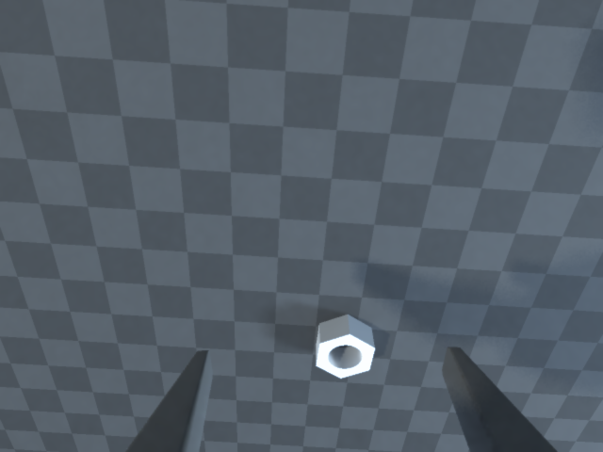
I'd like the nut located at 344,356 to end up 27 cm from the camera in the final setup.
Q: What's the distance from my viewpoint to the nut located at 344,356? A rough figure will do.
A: 22 cm.
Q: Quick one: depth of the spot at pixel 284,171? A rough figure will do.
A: 17 cm.
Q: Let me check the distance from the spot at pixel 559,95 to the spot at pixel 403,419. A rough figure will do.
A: 19 cm.
